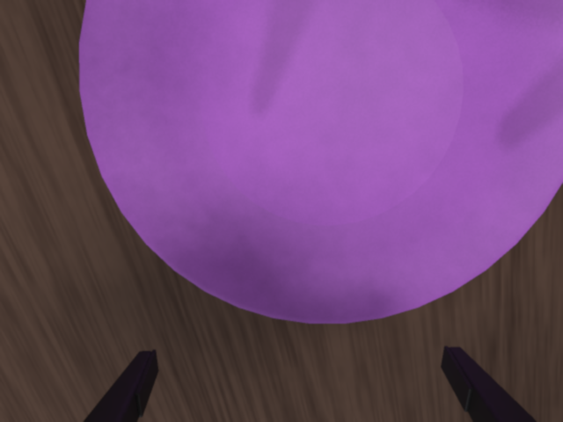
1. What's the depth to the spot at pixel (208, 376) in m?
0.248 m
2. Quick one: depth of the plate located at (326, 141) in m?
0.192 m
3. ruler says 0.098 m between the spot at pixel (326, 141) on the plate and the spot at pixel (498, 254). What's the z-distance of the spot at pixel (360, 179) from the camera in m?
0.208 m
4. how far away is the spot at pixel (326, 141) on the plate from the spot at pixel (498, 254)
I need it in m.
0.098 m
